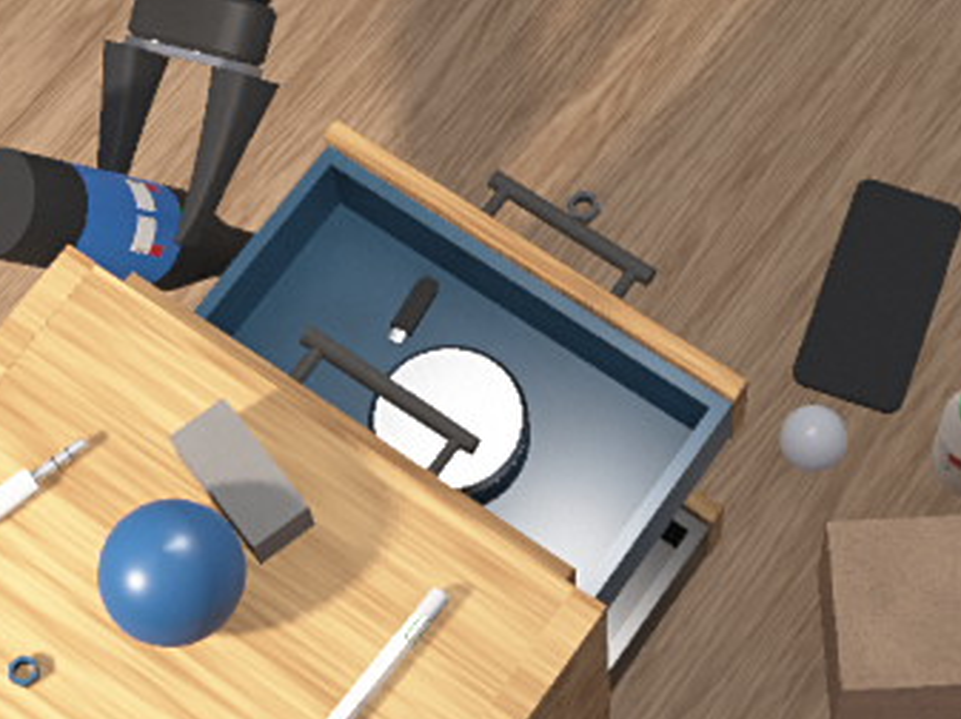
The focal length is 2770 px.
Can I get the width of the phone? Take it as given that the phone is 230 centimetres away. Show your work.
Distance from the camera = 230.0 cm (as stated)
Edge pixels: (825, 278), (931, 313)
Size in pixels = √((931 − 825)² + (313 − 278)²) = 112 px
Actual size = distance from the camera × size in pixels ÷ focal length = 230.0 × 112 ÷ 2770 = 9.3 cm
